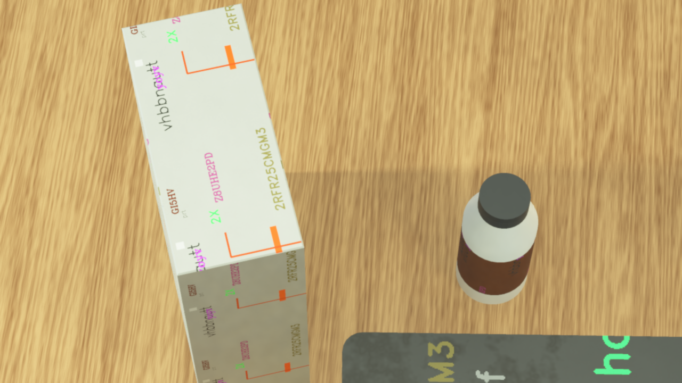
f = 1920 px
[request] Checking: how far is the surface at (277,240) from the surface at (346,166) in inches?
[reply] 10
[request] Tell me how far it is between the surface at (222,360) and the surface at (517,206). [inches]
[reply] 8
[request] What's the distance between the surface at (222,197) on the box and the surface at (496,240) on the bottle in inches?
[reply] 8
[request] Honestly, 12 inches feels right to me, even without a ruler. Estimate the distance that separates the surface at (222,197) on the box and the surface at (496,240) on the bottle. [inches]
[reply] 8
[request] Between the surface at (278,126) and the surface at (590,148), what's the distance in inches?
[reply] 8
